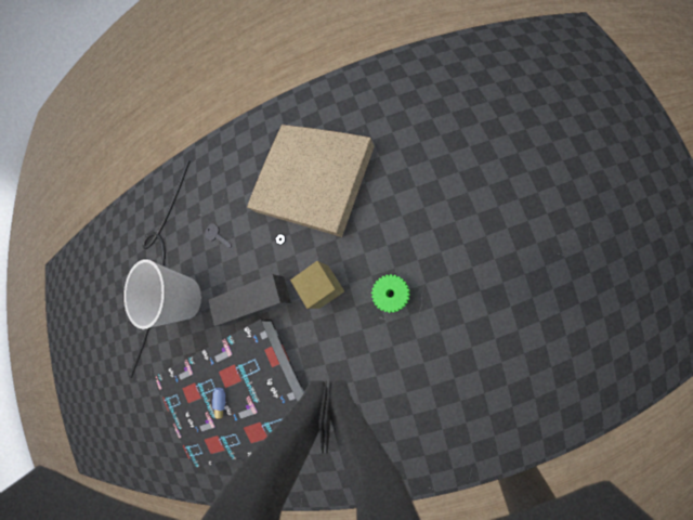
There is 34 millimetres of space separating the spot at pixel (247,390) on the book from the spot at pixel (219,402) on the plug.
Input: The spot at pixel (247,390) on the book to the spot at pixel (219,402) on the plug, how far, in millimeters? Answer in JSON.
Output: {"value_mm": 34}
